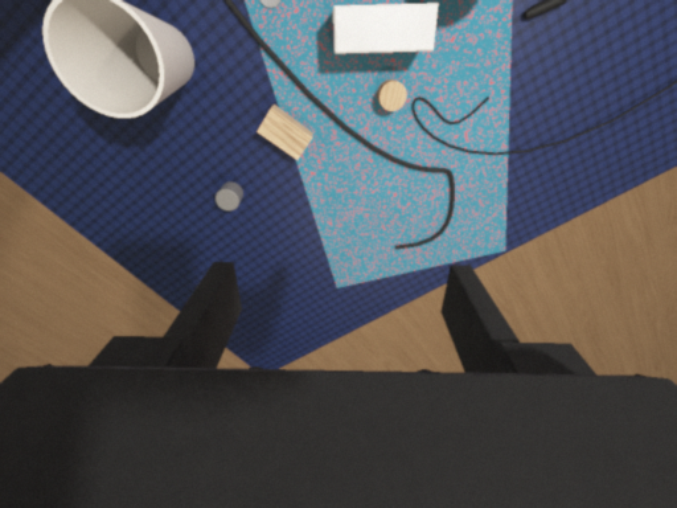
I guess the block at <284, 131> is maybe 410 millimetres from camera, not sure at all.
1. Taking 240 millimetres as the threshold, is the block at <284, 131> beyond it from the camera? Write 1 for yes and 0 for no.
1
